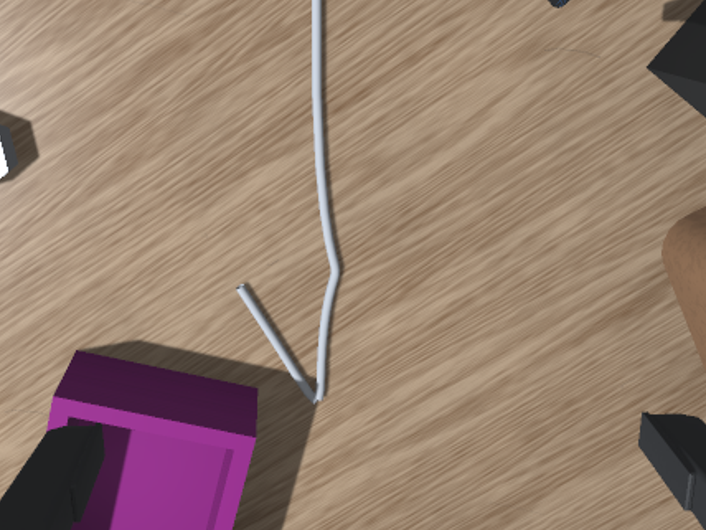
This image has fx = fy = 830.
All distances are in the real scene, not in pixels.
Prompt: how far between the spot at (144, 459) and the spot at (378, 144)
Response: 17.4cm

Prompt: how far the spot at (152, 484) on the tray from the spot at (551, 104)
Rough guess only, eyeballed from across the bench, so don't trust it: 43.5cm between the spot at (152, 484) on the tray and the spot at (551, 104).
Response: 23.8cm

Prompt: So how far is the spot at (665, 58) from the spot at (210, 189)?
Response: 18.3cm

